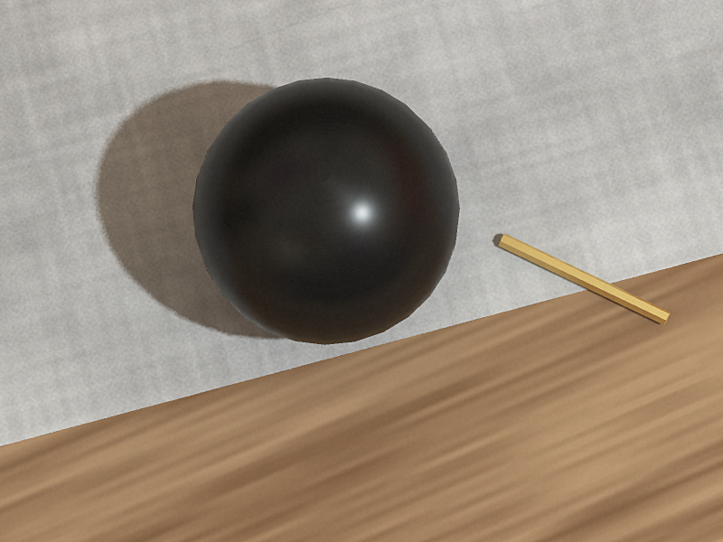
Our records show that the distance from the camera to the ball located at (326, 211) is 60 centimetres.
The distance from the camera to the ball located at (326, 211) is 60 centimetres.
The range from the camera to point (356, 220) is 60.1 centimetres.
